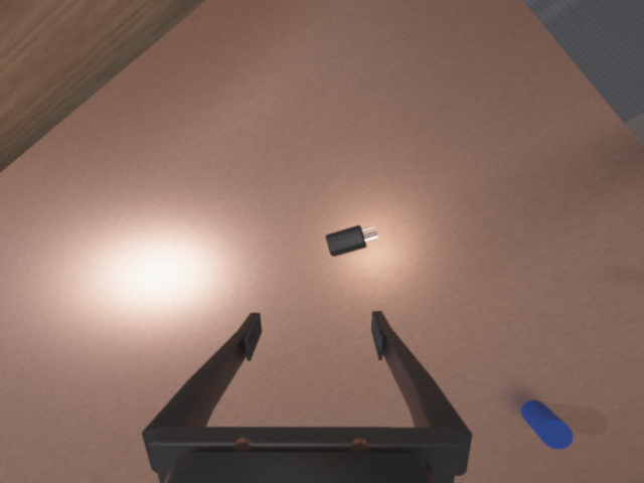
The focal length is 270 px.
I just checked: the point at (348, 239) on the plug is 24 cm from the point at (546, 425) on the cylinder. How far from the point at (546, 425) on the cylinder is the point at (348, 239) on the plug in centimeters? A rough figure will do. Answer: 24
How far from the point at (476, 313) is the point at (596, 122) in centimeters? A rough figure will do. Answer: 22
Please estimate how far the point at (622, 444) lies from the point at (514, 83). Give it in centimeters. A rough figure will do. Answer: 37
